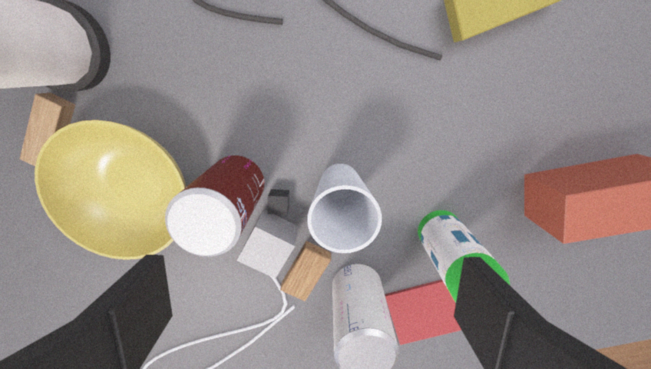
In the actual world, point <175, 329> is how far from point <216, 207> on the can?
around 0.302 metres
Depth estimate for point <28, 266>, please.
around 0.432 metres
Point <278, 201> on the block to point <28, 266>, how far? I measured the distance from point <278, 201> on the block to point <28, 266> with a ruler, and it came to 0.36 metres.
0.36 metres
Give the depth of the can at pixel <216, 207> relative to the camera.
around 0.27 metres
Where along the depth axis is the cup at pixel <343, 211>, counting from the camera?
around 0.364 metres
